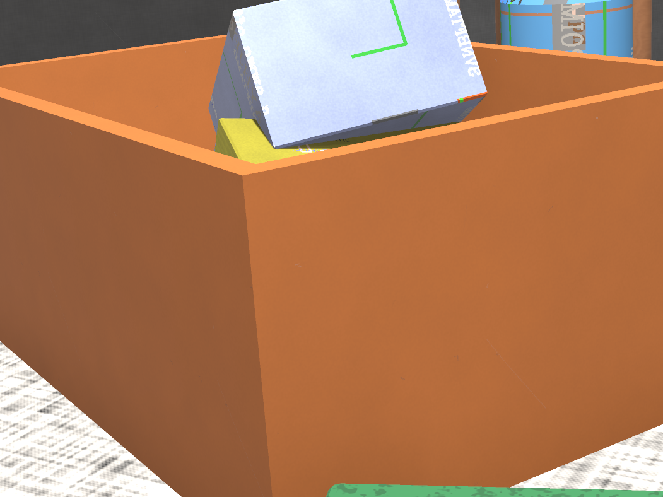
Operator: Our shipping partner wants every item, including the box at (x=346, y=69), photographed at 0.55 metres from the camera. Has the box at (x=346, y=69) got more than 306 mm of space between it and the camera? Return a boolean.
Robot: True
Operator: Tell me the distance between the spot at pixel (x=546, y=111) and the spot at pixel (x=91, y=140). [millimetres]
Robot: 149 mm
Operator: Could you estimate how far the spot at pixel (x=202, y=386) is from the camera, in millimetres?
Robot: 358 mm
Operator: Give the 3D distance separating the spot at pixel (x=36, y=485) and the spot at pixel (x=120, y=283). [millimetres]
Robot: 77 mm
